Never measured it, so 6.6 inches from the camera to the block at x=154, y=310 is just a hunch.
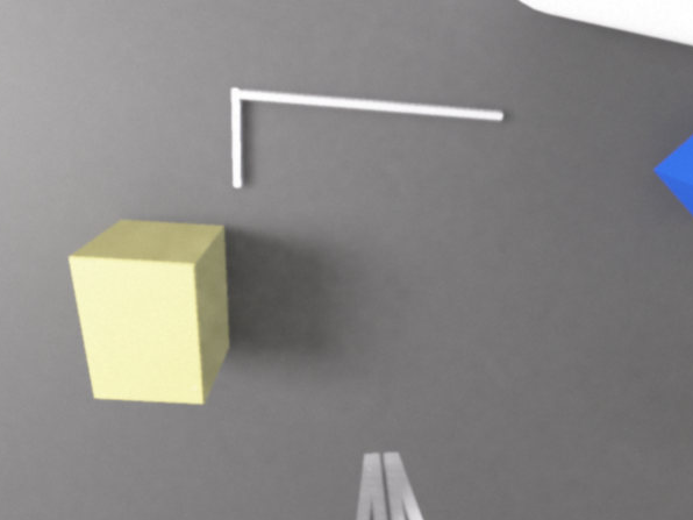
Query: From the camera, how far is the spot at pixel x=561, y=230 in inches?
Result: 6.7 inches
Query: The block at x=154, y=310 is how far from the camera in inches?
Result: 5.7 inches
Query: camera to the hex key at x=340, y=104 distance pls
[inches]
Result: 6 inches
